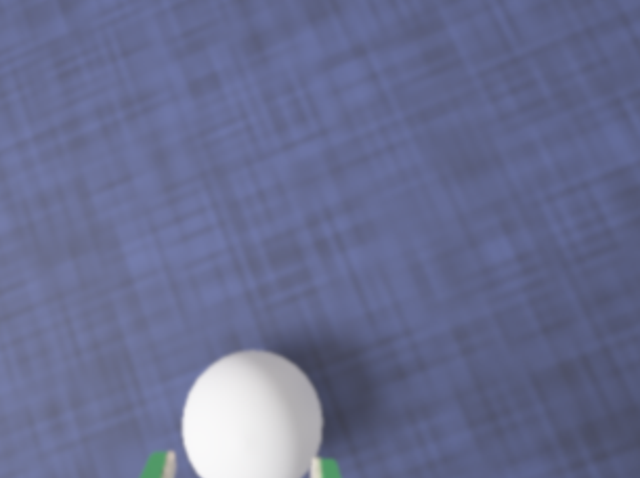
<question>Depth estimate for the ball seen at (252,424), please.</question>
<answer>144 mm</answer>
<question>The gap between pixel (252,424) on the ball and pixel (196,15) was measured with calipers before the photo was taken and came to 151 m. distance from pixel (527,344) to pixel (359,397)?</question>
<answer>59 mm</answer>
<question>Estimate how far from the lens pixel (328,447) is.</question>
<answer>185 mm</answer>
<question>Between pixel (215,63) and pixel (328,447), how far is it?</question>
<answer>146 mm</answer>
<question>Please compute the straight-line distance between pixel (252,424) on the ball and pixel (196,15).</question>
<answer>That 151 m doesn't fit this picture. I'd estimate 151 mm.</answer>
